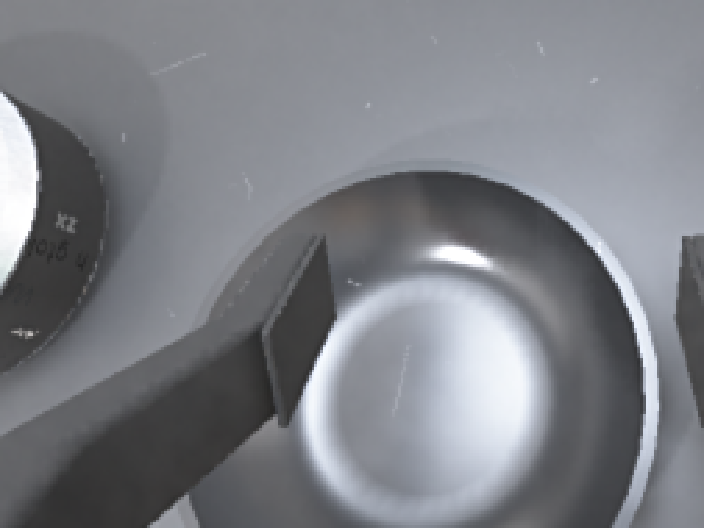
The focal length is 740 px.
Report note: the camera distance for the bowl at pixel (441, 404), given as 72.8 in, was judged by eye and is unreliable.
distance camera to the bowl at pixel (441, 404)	7.7 in
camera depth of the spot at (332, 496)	7.8 in
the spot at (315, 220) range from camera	7.9 in
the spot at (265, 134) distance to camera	9.2 in
